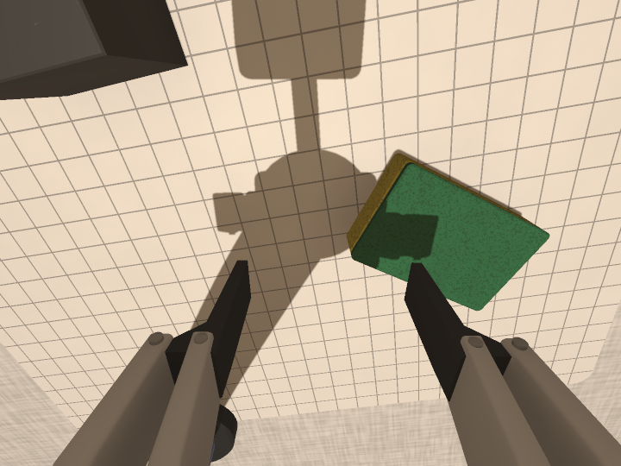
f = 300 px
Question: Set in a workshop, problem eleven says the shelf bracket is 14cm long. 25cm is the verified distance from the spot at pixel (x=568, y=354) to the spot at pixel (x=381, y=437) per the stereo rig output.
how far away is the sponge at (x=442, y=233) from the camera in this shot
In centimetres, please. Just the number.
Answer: 22.2

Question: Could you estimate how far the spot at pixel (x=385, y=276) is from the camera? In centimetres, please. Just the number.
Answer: 28.5

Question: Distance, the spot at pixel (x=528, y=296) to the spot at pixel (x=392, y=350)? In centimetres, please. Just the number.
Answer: 14.7

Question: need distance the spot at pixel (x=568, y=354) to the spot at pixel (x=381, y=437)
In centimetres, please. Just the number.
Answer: 25

